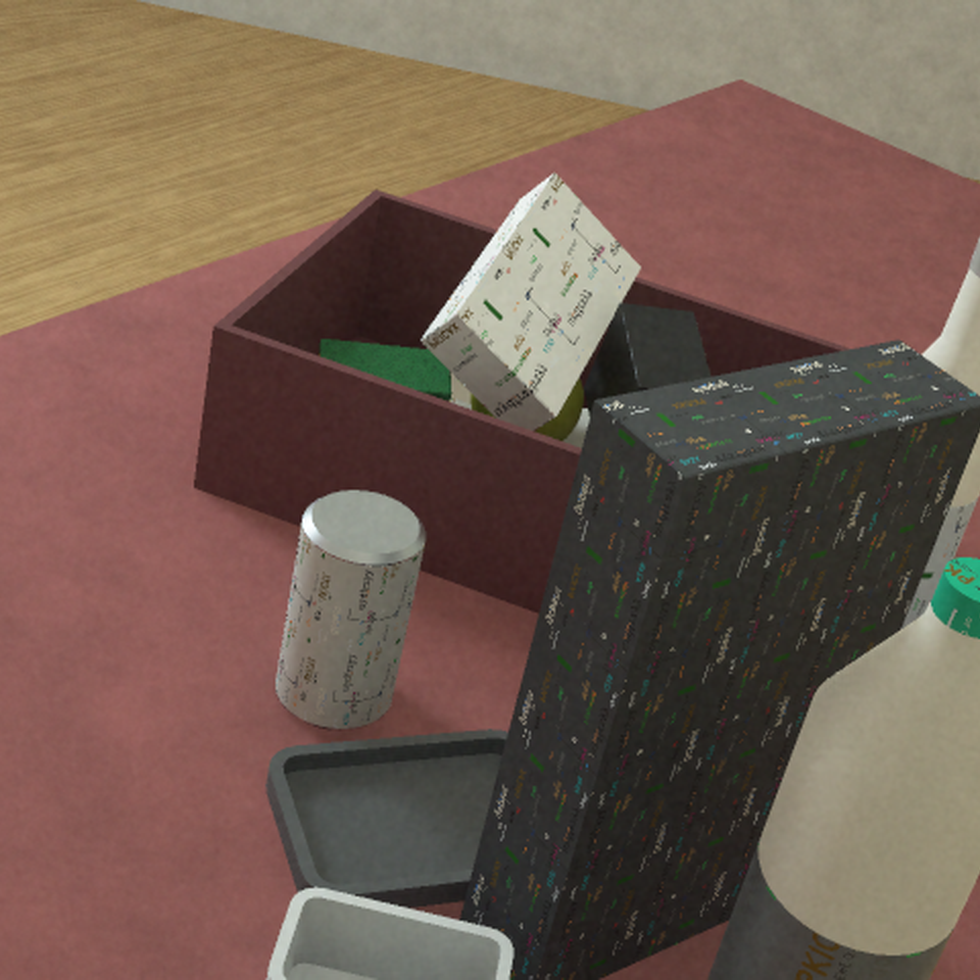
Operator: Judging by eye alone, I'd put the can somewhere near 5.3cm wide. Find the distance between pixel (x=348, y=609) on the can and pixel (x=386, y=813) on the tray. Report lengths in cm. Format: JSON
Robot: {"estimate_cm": 10.9}
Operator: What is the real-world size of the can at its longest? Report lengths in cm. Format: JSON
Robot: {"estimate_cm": 13.3}
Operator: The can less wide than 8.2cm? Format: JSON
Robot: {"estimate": true}
